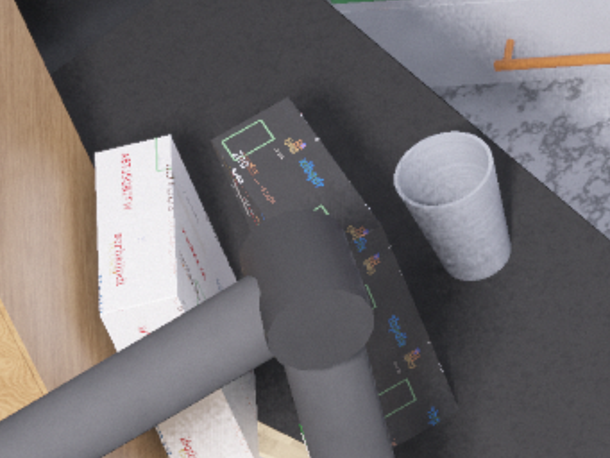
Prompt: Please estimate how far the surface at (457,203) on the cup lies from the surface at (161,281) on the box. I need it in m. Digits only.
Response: 0.25

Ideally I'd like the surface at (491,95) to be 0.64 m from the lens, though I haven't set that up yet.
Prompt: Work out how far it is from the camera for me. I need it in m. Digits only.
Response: 4.74

